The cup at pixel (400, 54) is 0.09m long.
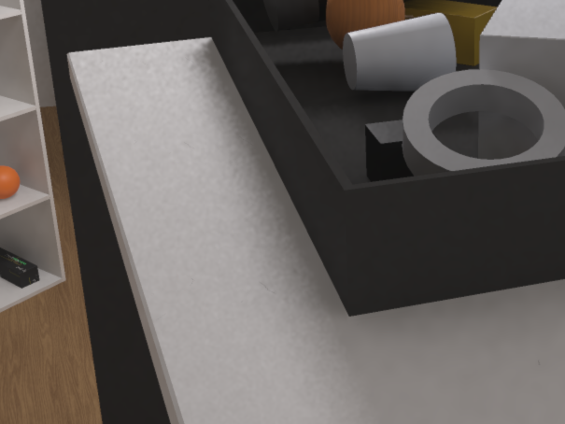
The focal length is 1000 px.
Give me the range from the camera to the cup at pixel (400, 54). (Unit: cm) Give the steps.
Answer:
True span: about 9.0 cm, as given
Opposite edges: (345, 69), (453, 46)
Span in the image = sqrt((453 - 345)^2 + (69 - 46)^2) = 110 px
Distance = focal length * true span / span in the image = 1000 * 9.0 / 110 = 81.8 cm
